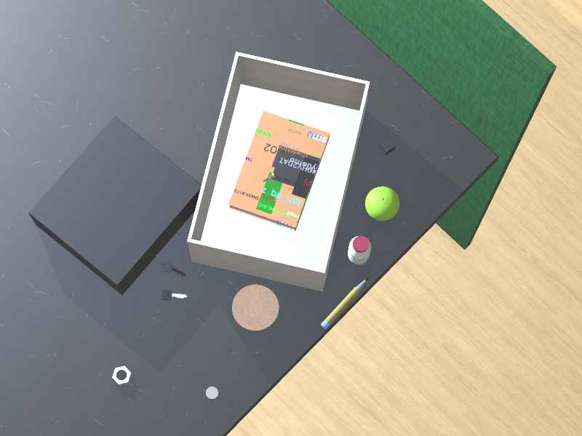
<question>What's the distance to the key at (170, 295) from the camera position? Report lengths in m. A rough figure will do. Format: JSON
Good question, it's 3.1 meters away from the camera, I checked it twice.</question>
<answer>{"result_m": 3.1}</answer>
